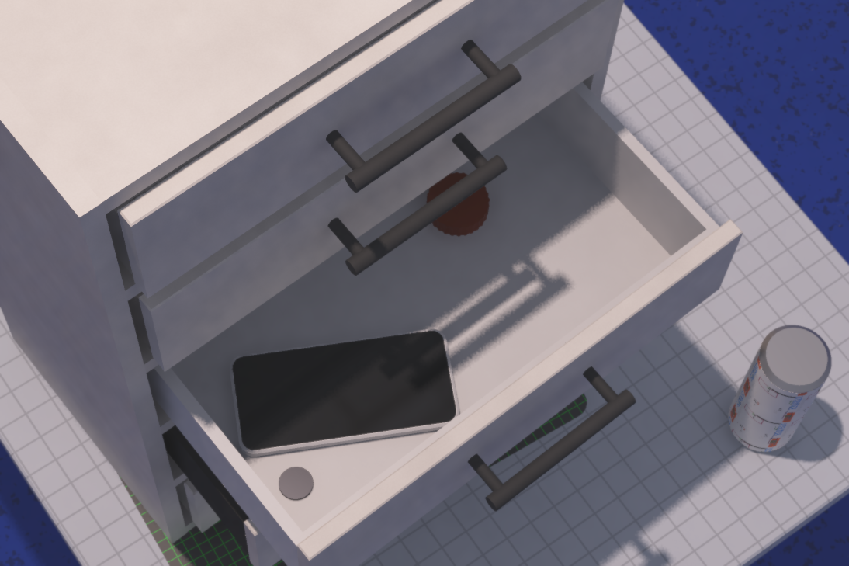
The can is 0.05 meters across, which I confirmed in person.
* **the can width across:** 0.05 meters
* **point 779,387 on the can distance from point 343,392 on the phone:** 0.33 meters
